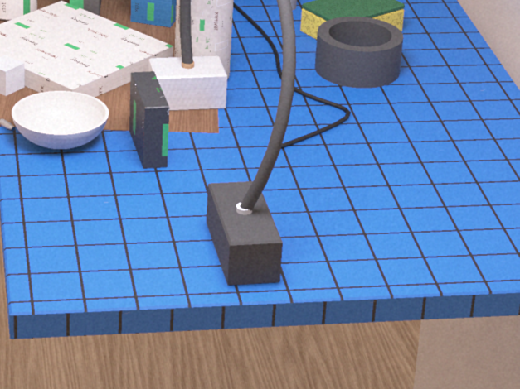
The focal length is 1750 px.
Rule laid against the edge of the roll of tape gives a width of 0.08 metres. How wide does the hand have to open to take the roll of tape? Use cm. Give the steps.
True size = 8.0 cm (given)
So the width is 8.0 cm.
